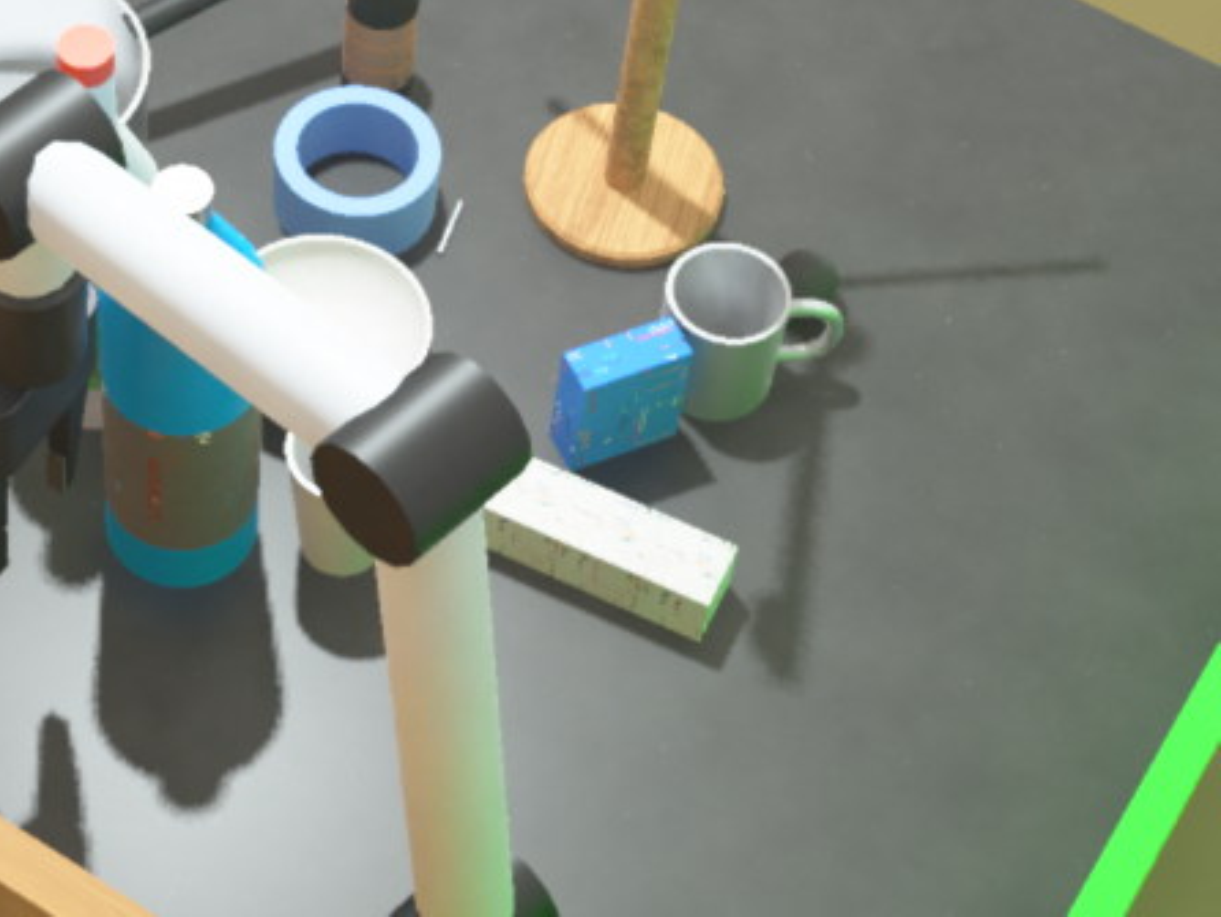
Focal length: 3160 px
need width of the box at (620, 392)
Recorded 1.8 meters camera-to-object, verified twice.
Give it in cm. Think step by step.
Depth = 180.0 cm, as given
Opposite edges: (553, 417), (687, 370)
Apparent size = √((687 − 553)² + (417 − 370)²) = 142 px
Physical size = depth × apparent size ÷ focal length = 180.0 × 142 ÷ 3160 = 8.1 cm
